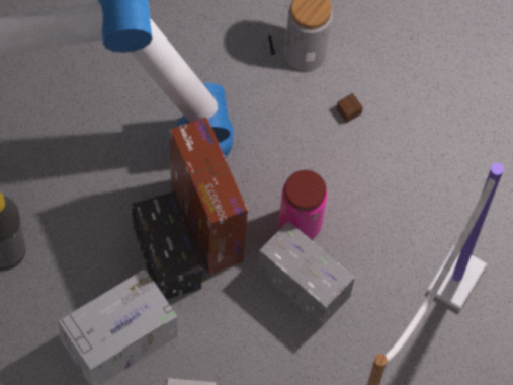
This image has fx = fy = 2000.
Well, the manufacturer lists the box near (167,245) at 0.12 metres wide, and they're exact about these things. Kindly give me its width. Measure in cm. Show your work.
Real size = 12.0 cm (as stated)
So the width is 12.0 cm.
